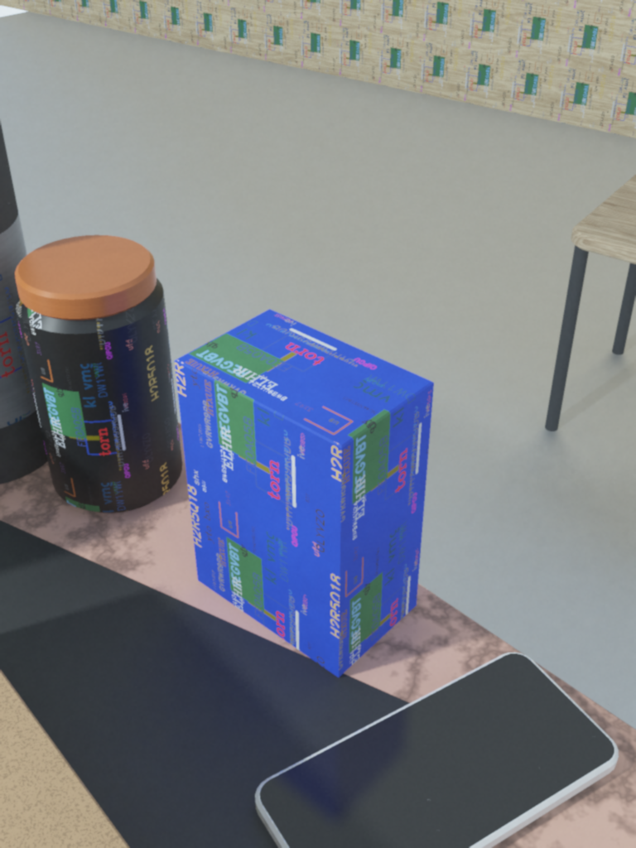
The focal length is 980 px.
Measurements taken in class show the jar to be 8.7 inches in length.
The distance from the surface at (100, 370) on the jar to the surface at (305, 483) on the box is 8.3 inches.
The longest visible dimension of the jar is 8.7 inches.
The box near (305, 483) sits 23.1 inches from the camera.
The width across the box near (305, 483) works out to 6.5 inches.
